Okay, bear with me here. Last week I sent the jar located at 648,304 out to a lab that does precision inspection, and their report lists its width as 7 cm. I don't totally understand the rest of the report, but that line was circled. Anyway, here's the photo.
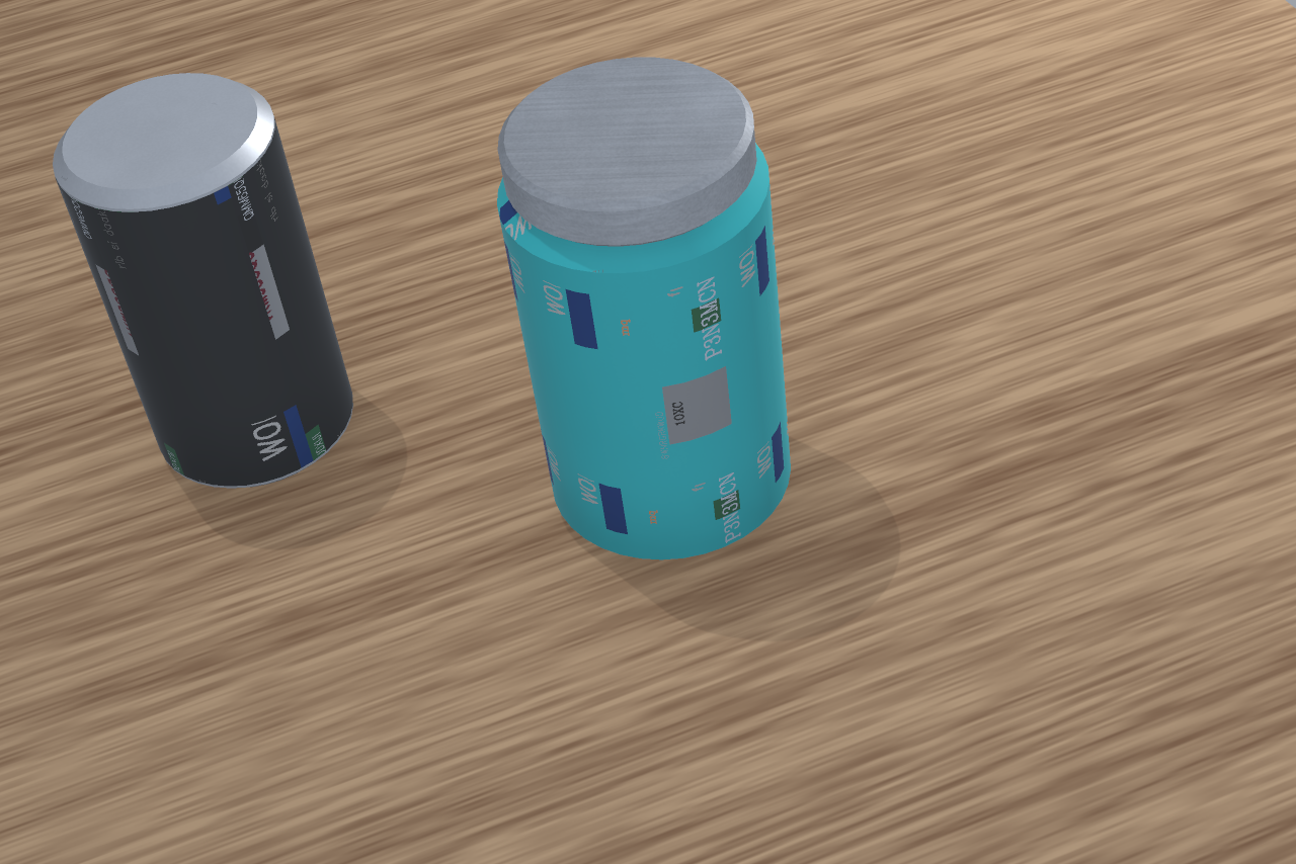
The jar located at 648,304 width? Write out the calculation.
Physical size = 7.0 cm (given)
There's nothing to calculate: the width is 7.0 cm.
